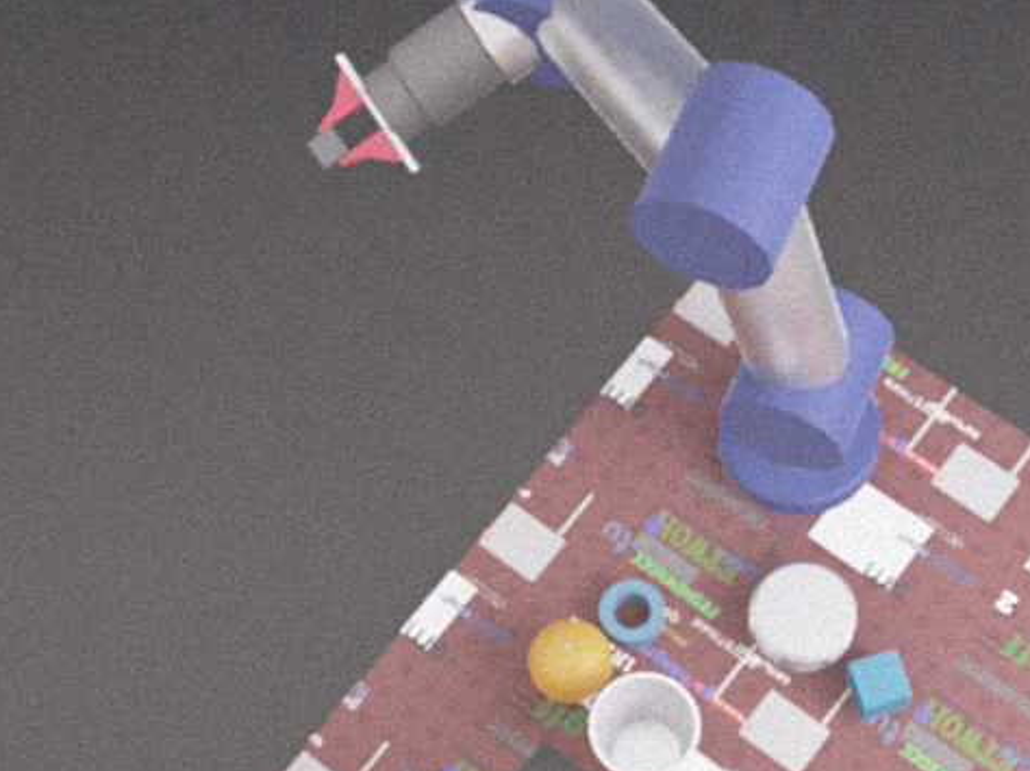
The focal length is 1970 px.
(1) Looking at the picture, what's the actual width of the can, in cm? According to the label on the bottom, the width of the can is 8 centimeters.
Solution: 8 centimeters
